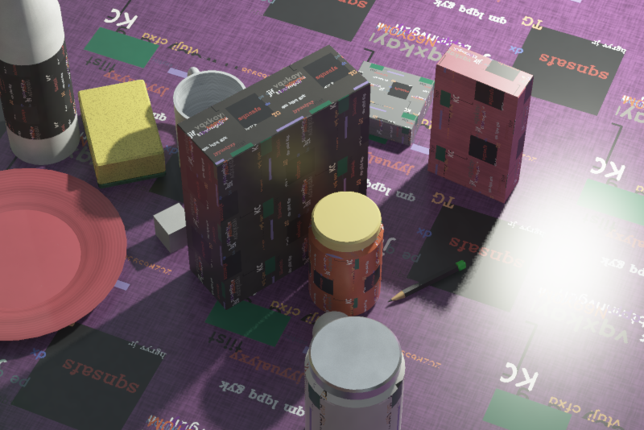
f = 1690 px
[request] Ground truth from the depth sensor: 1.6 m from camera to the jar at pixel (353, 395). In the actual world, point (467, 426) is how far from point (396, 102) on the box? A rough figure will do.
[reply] 0.4 m
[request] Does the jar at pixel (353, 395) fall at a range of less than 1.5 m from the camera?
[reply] nope
